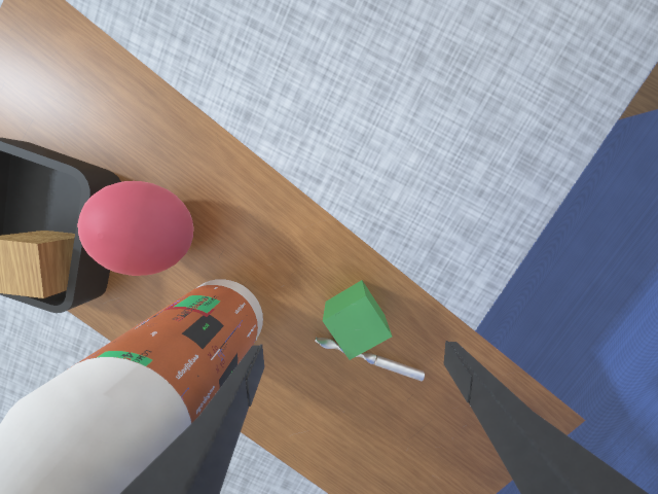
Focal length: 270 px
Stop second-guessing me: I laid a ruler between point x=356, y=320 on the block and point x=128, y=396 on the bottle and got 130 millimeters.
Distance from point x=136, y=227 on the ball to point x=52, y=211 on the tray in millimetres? approx. 128 millimeters
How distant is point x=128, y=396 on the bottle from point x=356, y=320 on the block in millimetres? 130 millimeters
